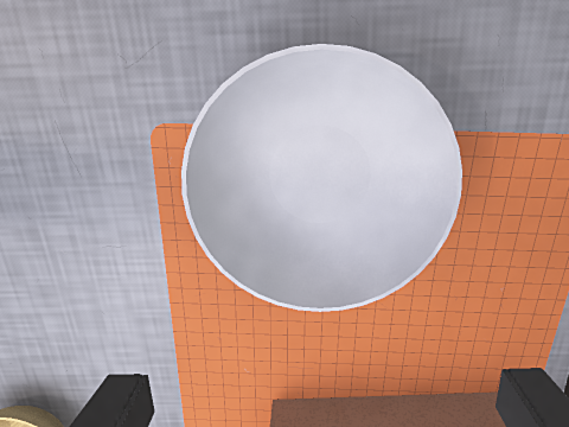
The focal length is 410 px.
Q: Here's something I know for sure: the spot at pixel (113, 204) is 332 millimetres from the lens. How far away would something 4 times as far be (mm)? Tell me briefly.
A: That would be 1328 millimetres.
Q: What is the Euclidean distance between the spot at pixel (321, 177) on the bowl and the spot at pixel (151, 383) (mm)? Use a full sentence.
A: In the real scene, the spot at pixel (321, 177) on the bowl and the spot at pixel (151, 383) are separated by 264 millimetres, point to point.
